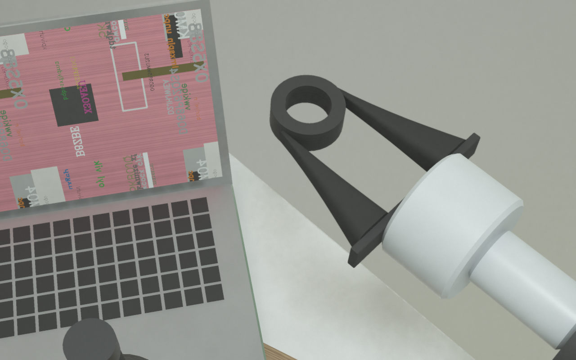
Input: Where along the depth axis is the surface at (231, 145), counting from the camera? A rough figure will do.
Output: Along the camera's viewing axis, the surface at (231, 145) is 1.89 m out.
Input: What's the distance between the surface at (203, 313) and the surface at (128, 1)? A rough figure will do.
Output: The segment joining the surface at (203, 313) and the surface at (128, 1) has a length of 1.38 m.
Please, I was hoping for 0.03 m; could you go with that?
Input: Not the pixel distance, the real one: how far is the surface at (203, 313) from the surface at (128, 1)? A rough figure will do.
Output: A string stretched from the surface at (203, 313) to the surface at (128, 1) would measure 1.38 m.
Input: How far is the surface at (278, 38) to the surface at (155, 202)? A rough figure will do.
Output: The vector from the surface at (278, 38) to the surface at (155, 202) has a length of 1.19 m.
